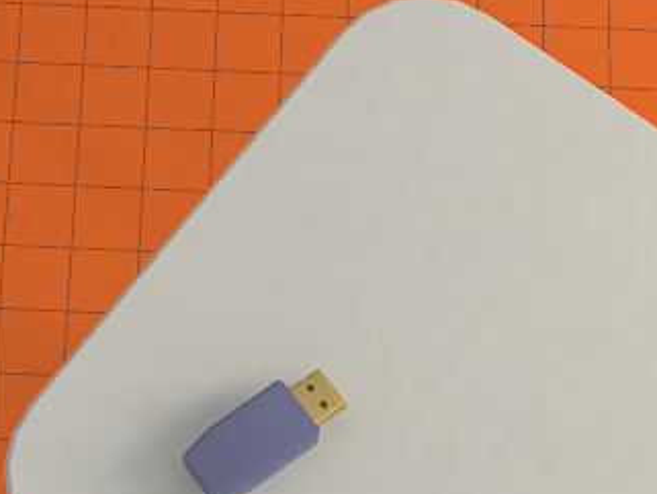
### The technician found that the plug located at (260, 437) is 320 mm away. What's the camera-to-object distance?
320 mm, as you mentioned.

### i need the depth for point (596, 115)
350 mm.

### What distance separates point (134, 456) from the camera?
The depth is 324 mm.

